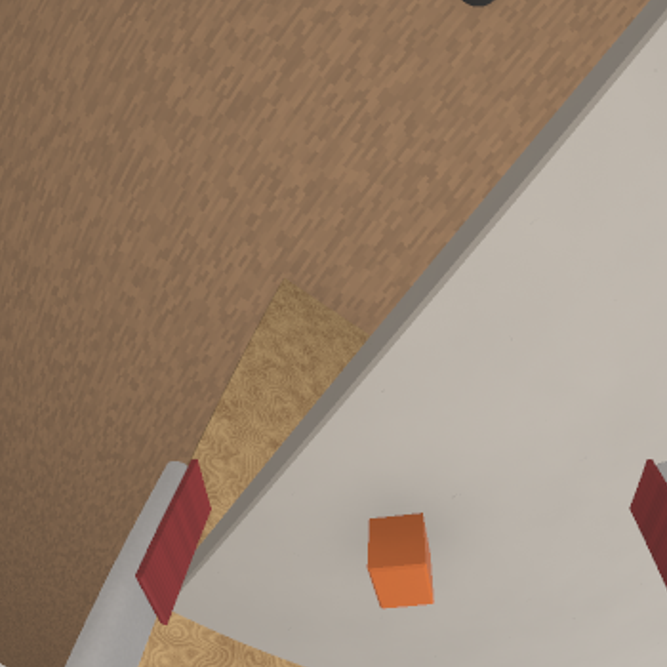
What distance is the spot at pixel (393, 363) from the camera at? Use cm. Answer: 20.2 centimetres
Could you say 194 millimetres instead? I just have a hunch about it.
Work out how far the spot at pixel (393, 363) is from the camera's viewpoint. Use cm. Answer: 20.2 centimetres
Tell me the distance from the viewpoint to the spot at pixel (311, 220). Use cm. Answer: 111 centimetres
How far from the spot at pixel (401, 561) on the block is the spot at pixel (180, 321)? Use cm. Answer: 113.5 centimetres
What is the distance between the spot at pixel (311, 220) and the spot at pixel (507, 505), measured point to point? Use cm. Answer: 94.9 centimetres
